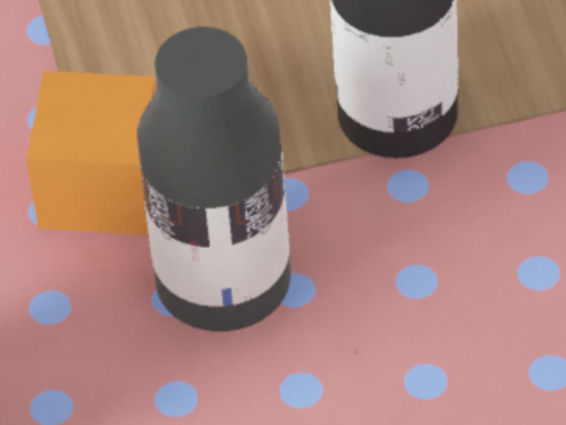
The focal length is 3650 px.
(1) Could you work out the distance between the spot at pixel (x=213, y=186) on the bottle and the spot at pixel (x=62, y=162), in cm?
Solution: Approx. 8.1 centimeters
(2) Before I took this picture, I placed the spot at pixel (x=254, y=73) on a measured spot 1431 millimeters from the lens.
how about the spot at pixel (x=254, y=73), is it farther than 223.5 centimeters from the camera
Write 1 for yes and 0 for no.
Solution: 0
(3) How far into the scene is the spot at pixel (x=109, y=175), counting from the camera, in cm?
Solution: Approx. 135.8 centimeters
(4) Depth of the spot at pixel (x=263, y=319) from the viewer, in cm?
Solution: Approx. 136 centimeters
